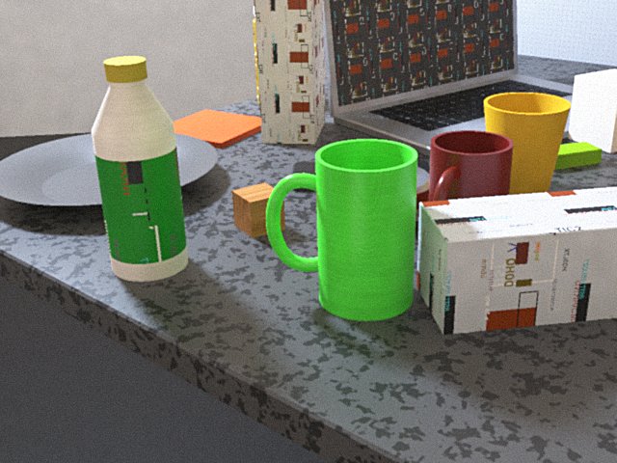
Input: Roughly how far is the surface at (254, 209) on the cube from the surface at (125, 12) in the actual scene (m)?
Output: 3.063
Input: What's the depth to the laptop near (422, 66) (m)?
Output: 1.041
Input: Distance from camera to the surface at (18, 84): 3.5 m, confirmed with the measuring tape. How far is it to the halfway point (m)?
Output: 1.75
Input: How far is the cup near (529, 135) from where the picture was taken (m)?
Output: 0.685
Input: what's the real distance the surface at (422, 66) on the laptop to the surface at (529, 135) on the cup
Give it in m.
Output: 0.37
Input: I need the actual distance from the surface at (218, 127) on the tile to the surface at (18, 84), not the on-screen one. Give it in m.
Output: 2.887
